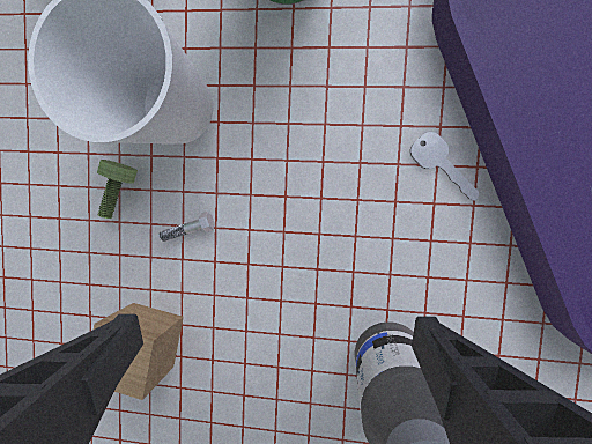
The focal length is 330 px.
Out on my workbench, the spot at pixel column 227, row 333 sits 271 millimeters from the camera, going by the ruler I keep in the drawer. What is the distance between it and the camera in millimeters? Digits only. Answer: 271
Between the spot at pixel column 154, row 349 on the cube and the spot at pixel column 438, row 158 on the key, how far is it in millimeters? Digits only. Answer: 245
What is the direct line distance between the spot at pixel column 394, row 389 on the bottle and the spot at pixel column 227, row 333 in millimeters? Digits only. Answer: 146
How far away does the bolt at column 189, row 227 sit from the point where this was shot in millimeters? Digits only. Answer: 256
